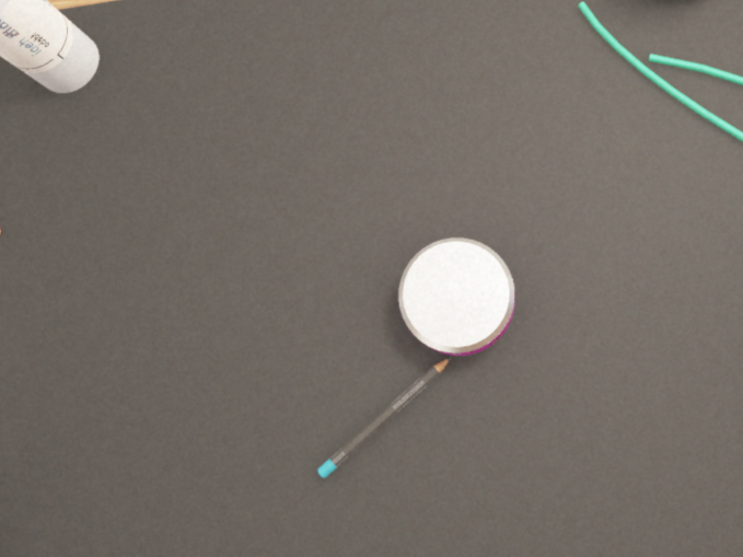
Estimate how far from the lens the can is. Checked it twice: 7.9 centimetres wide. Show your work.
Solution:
Real size ≈ 7.9 cm (from the question)
Edge pixels: (398, 296), (513, 296)
Size in the image = 513 - 398 = 115 px
Focal length ≈ 710 px
Distance = focal length × real size / size in the image = 710 × 7.9 / 115 = 48.8 cm
